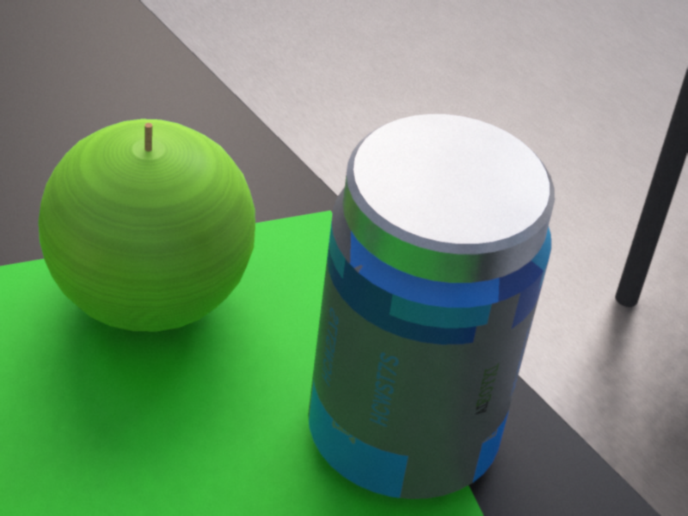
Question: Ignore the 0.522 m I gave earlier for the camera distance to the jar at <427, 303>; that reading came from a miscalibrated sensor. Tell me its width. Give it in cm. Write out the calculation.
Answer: Distance ≈ 43.5 cm
Endpoints: (324, 281), (529, 332)
Apparent size = √((529 − 324)² + (332 − 281)²) = 211 px
Focal length ≈ 1480 px
Actual size = distance × apparent size ÷ focal length = 43.5 × 211 ÷ 1480 = 6.2 cm
